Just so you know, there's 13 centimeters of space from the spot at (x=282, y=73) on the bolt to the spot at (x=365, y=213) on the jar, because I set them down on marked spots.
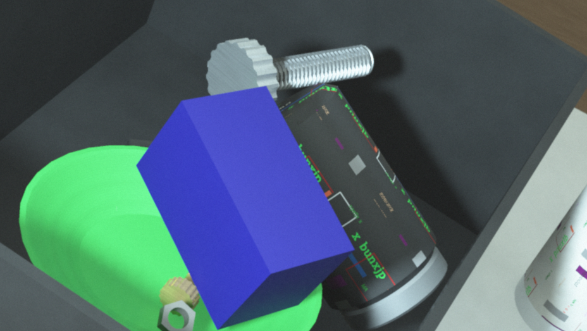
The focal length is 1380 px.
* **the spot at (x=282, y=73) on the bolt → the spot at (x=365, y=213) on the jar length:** 13 centimeters
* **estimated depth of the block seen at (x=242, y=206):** 90 centimeters
